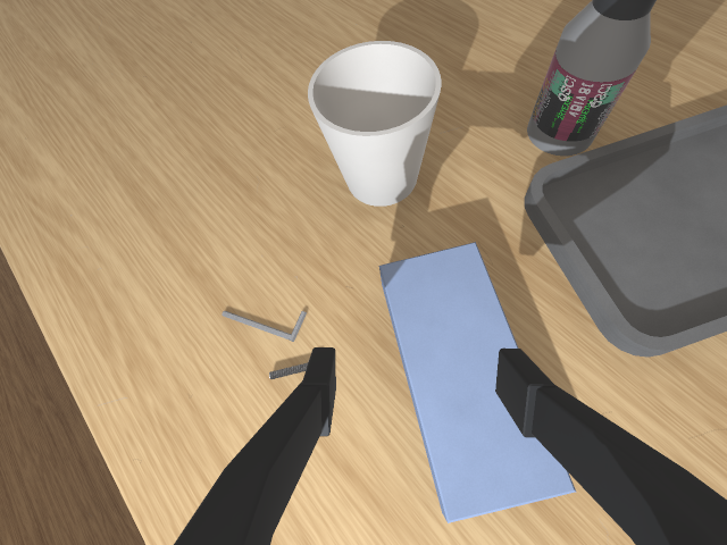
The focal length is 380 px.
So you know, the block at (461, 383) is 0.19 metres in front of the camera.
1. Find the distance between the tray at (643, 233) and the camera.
~0.244 metres
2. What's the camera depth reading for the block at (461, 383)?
0.19 metres
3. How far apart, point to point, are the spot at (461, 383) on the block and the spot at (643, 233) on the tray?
~0.161 metres
